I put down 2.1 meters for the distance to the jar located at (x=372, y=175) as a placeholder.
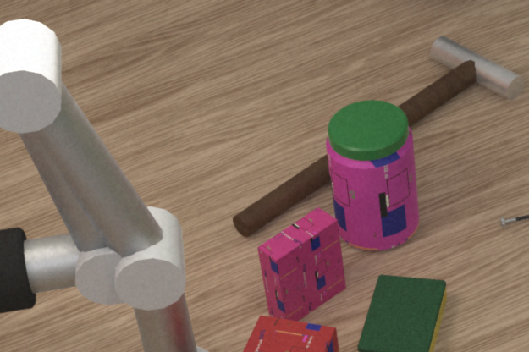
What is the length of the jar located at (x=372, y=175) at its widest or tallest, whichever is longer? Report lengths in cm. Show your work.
Depth ~ 160.5 cm
Opposite edges: (365, 101), (380, 250)
Size in the image = sqrt((380 - 365)**2 + (250 - 101)**2) = 150 px
Focal length ~ 1690 px
Physical size = depth * size in the image / focal length = 160.5 * 150 / 1690 = 14.2 cm
